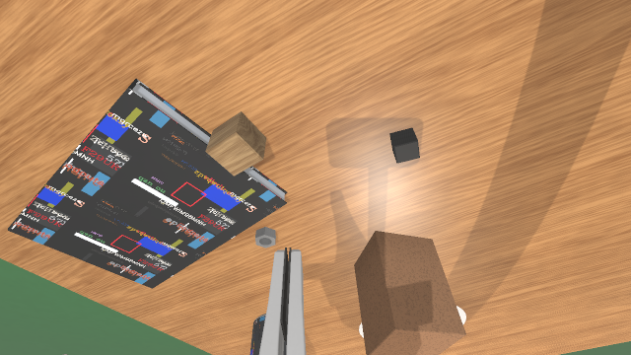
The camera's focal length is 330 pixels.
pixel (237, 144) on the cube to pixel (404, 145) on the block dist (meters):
0.12
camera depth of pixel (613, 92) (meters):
0.24
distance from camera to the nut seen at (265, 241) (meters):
0.33
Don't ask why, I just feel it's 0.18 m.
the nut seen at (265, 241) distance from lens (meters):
0.33
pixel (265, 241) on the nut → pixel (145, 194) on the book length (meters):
0.12
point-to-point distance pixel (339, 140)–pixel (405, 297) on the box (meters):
0.15
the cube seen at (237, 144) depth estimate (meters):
0.22
